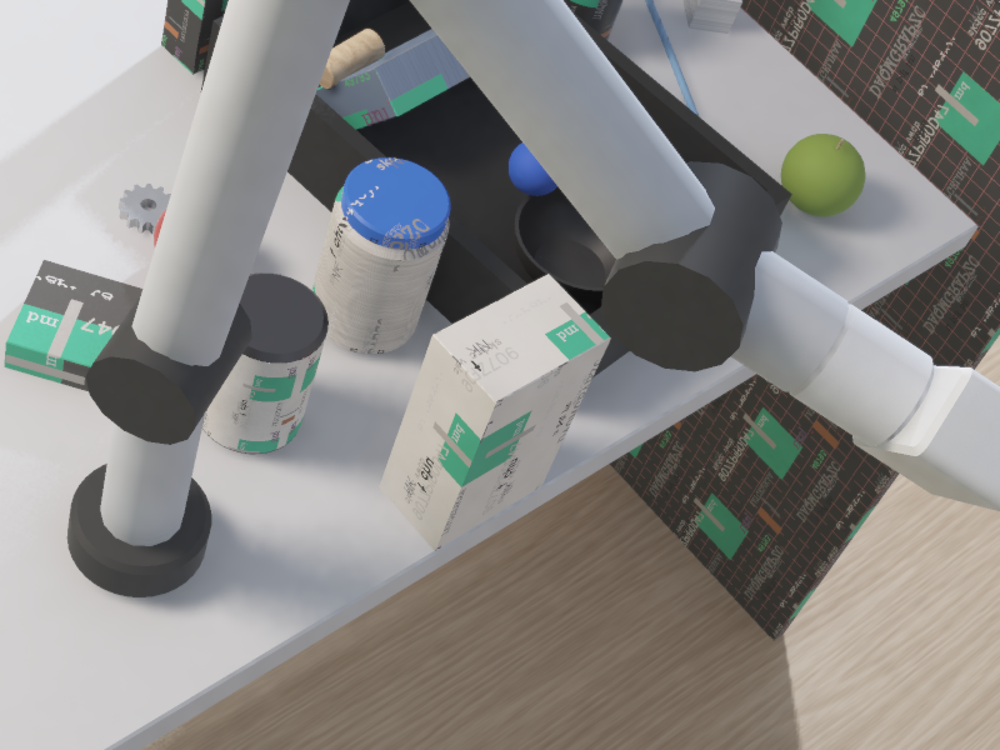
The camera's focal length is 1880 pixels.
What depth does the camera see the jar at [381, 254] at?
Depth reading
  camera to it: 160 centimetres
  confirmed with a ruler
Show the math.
Depth ≈ 160.0 cm, as given
Answer: 160.0 cm
